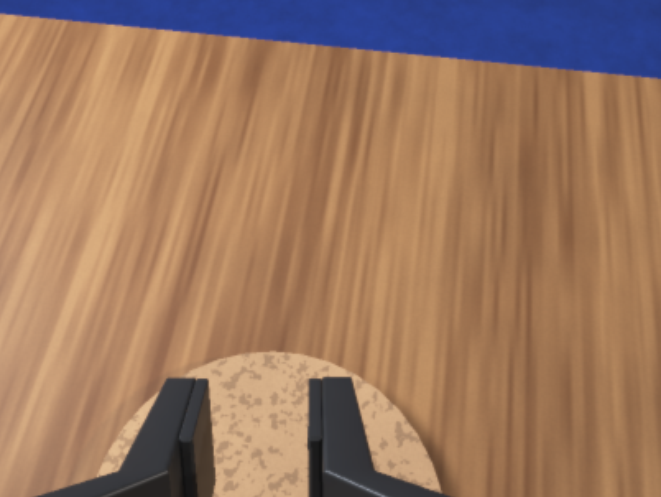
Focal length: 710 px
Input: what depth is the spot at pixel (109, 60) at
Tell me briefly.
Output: The spot at pixel (109, 60) sits 25.8 centimetres from the camera.
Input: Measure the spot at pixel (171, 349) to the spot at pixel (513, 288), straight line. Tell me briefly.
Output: Going straight from the spot at pixel (171, 349) to the spot at pixel (513, 288) covers 10.2 centimetres.
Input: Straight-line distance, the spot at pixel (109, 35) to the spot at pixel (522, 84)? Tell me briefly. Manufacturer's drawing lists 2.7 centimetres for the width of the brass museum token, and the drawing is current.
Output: Between the spot at pixel (109, 35) and the spot at pixel (522, 84), the distance is 15.2 centimetres.
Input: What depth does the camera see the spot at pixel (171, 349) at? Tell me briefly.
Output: The distance between the lens and the spot at pixel (171, 349) is 20.2 centimetres.
